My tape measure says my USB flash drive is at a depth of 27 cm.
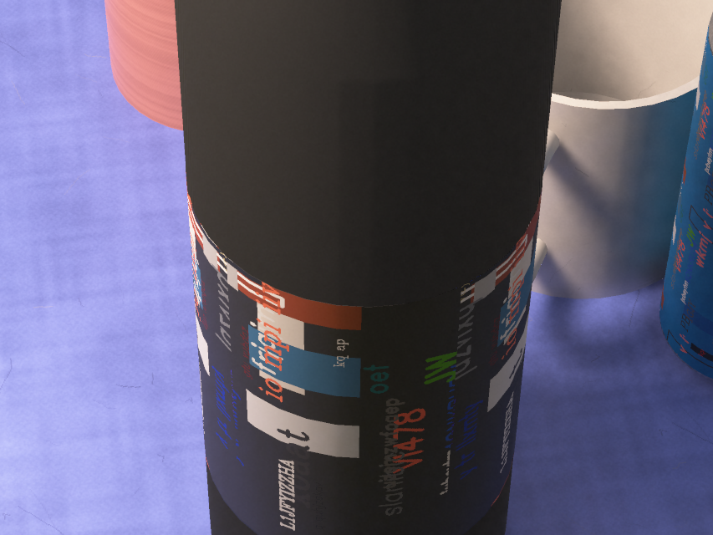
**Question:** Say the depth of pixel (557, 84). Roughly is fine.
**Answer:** 82 cm or so.

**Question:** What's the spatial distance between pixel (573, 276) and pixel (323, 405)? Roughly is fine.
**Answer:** The distance is about 18 cm.

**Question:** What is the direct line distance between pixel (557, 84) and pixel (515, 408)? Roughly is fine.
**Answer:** approx 19 cm

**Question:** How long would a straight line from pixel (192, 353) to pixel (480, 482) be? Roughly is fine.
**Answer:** 14 cm or so.

